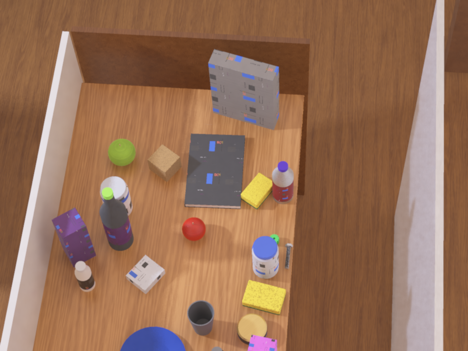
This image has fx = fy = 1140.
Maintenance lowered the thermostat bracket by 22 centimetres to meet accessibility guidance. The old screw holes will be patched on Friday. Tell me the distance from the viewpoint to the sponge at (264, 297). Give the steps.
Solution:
True size ≈ 7.7 cm
Edge pixels: (260, 310), (267, 284)
Size in the image = √((267 - 260)² + (310 - 284)²) = 27 px
Depth = focal length × true size / size in the image = 1140 × 7.7 / 27 = 325.1 cm
